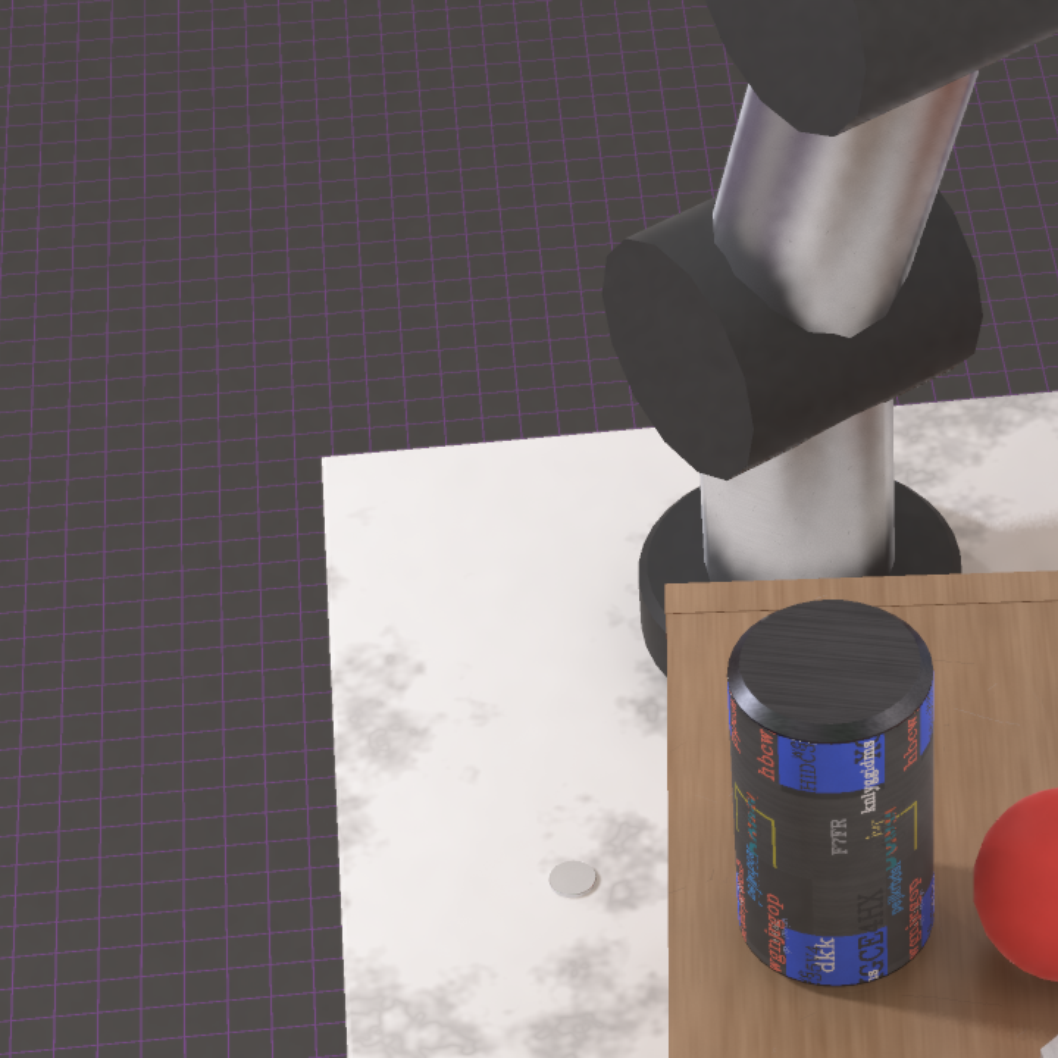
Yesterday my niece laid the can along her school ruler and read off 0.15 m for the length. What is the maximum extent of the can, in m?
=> 0.15 m
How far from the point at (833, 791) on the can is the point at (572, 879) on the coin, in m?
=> 0.43 m
